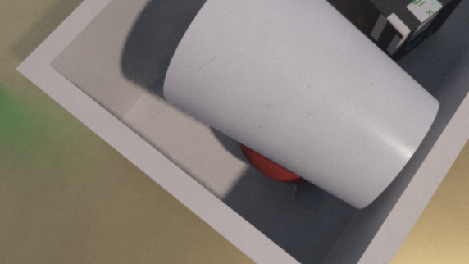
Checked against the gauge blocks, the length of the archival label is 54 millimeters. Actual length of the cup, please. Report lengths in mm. Approx. 105 millimeters.
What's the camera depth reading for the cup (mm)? Approx. 192 millimeters.
